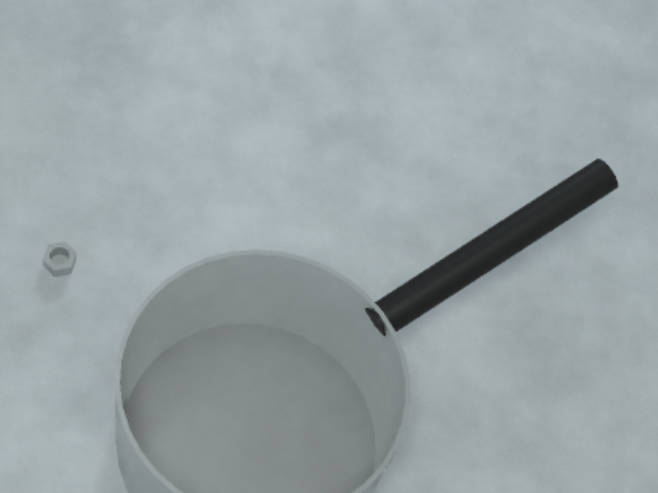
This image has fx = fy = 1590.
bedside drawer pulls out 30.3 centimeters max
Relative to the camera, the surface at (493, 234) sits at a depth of 96 centimeters.
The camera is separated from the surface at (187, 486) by 96.9 centimeters.
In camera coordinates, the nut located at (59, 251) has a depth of 103.2 centimeters.
